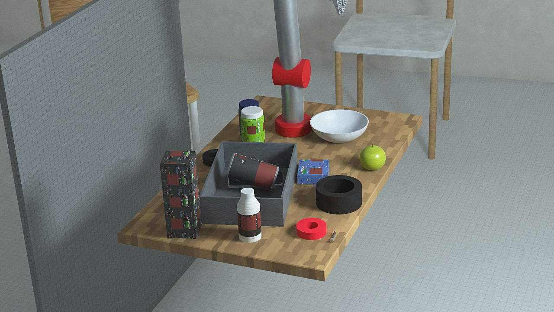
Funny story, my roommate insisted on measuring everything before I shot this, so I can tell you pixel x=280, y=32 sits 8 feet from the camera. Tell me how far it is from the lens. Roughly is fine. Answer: 8 feet
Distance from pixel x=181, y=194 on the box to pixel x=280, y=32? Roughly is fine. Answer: 2 feet
